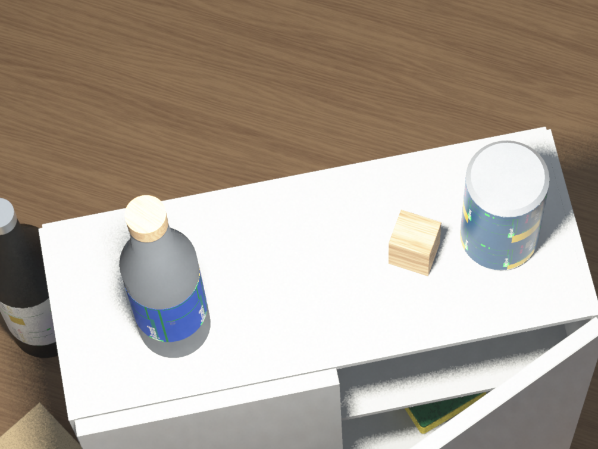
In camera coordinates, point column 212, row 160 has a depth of 2.19 m.
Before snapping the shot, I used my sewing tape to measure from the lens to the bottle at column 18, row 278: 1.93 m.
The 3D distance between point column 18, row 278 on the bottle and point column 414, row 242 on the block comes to 0.48 m.
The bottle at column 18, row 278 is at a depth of 1.93 m.
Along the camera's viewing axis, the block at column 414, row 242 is 1.63 m out.
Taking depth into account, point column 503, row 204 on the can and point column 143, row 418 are 0.34 m apart.
